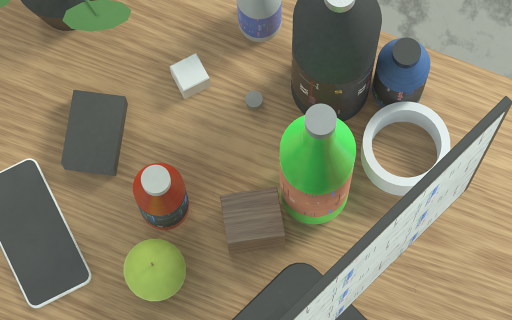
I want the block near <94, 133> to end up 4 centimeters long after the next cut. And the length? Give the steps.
Distance from the camera ≈ 173.3 cm
Edge pixels: (88, 172), (100, 93)
Size in pixels = √((100 - 88)² + (172 - 93)²) = 80 px
Focal length ≈ 1570 px
Physical size = distance from the camera × size in pixels / focal length = 173.3 × 80 / 1570 = 8.8 cm
